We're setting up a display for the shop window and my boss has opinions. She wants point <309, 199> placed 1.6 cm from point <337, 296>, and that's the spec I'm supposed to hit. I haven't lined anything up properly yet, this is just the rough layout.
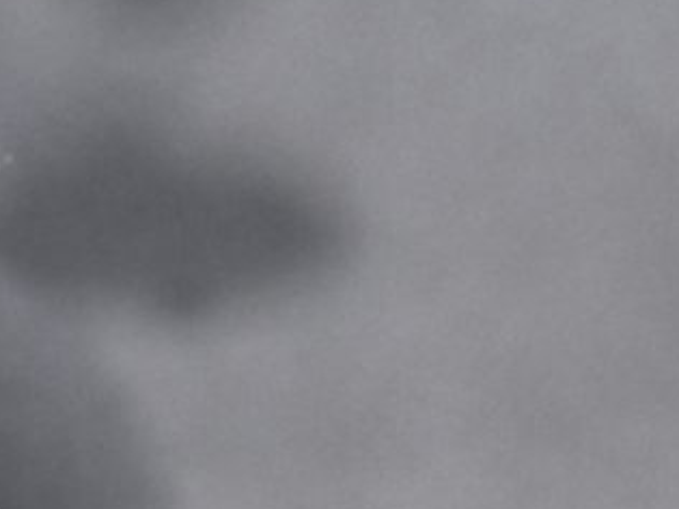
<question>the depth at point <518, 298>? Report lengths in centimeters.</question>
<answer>~17 cm.</answer>
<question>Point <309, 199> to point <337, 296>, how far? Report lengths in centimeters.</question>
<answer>~1.9 cm.</answer>
